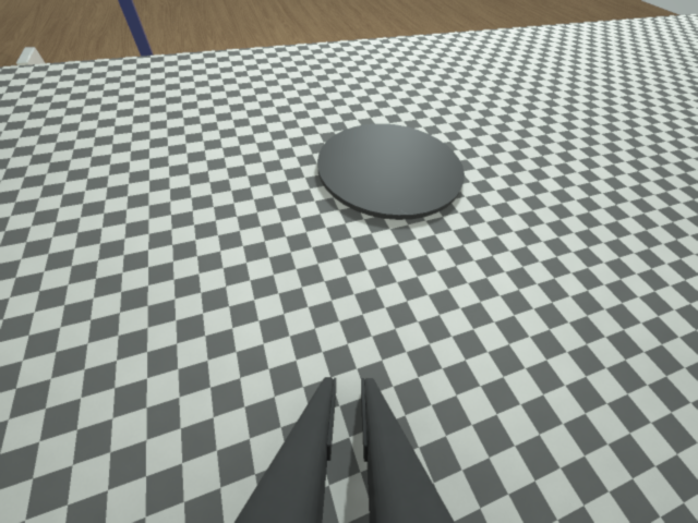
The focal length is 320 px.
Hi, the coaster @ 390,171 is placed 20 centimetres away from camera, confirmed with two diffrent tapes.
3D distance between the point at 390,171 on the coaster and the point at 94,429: 18.3 centimetres
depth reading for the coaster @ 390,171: 20 centimetres
